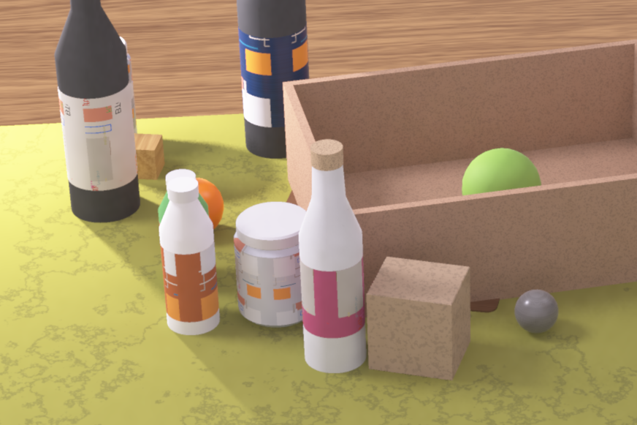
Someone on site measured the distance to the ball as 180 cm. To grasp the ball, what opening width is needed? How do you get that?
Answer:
Depth = 180.0 cm (as stated)
Endpoints: (515, 311), (558, 311)
Size in pixels = 558 − 515 = 43 px
Focal length ≈ 2320 px
Physical size = depth × size in pixels / focal length = 180.0 × 43 / 2320 = 3.3 cm
